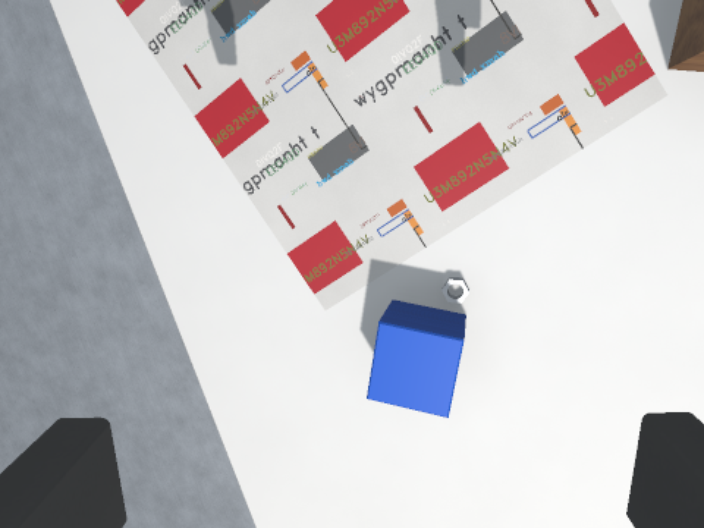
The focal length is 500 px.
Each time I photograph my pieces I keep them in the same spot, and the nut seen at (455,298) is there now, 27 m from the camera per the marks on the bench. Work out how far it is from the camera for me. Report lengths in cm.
27 m can't be right. It looks like about 27 cm.
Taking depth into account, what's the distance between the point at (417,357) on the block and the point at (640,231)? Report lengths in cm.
13.1 cm
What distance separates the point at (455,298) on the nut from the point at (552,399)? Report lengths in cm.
8 cm
